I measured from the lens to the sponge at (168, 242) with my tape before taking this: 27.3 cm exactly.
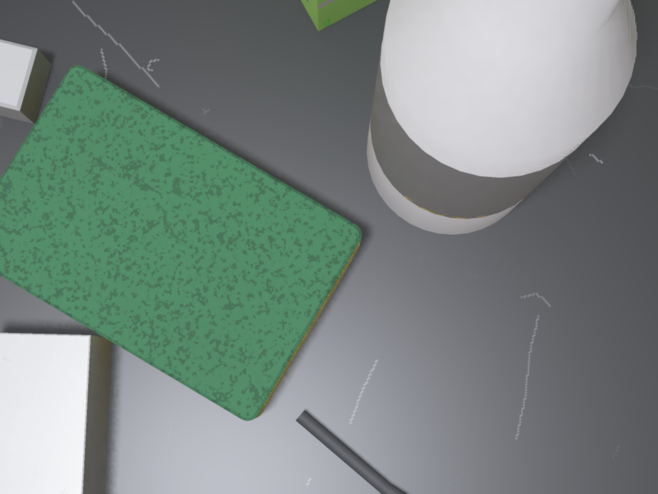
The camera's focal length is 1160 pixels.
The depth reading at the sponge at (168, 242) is 27.3 cm.
